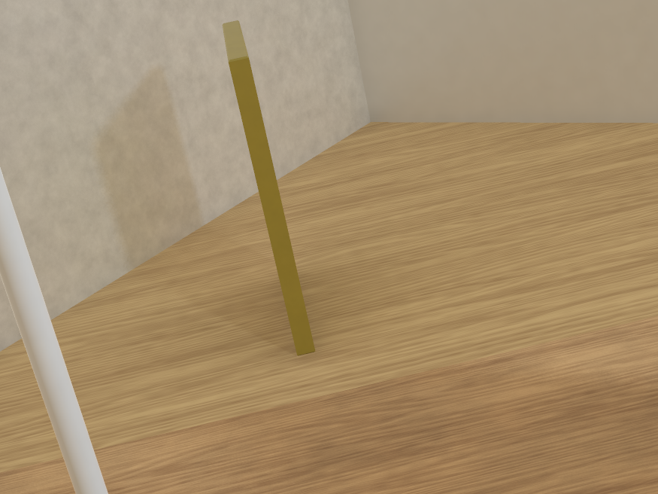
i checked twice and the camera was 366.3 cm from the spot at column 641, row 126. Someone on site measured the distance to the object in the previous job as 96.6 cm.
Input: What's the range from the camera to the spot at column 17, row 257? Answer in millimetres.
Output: 281 mm
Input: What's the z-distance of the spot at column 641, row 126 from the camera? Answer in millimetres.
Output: 3663 mm
